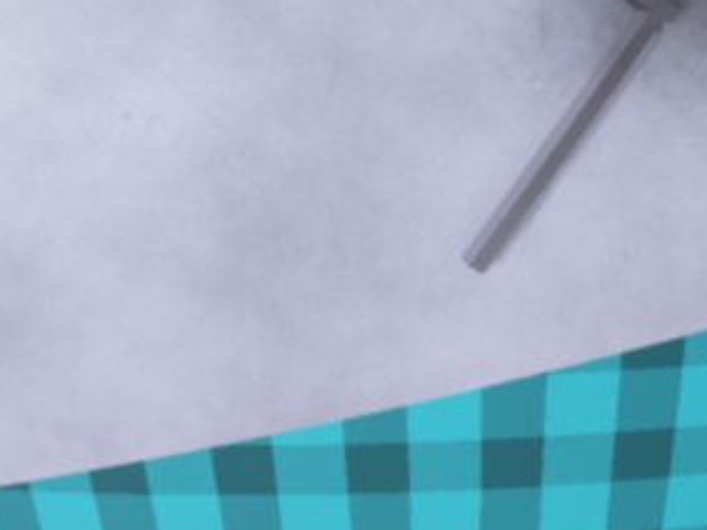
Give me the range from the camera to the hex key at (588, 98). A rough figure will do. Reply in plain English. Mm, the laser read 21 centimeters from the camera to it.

The stated value is 21 centimeters.

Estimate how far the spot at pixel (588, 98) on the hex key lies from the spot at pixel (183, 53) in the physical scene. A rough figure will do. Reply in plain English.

Straight line: 9 centimeters.

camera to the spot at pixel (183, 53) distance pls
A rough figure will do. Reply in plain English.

The camera is 22 centimeters from the spot at pixel (183, 53).

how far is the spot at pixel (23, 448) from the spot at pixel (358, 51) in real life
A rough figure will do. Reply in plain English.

It comes to 14 centimeters.

